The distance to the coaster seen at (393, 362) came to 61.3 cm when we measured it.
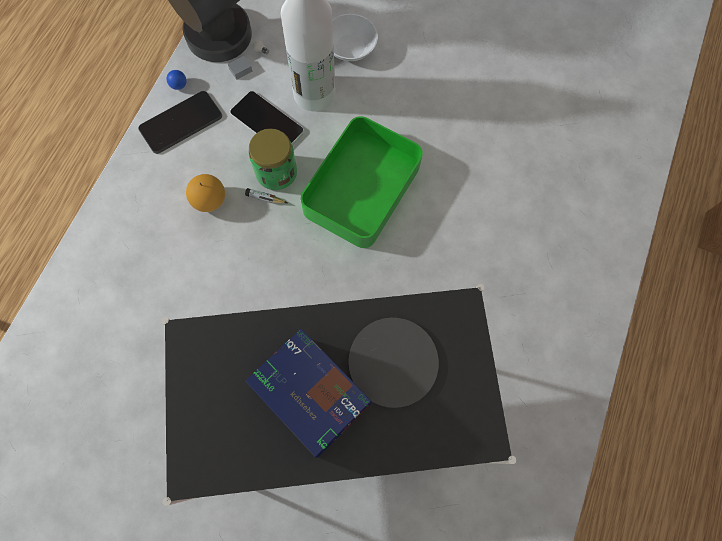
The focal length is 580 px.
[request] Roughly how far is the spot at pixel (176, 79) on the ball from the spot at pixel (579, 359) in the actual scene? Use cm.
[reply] 95.6 cm
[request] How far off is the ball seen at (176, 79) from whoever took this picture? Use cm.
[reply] 118.5 cm
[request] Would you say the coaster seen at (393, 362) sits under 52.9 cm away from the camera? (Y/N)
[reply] N
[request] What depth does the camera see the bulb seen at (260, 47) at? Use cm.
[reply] 123.4 cm
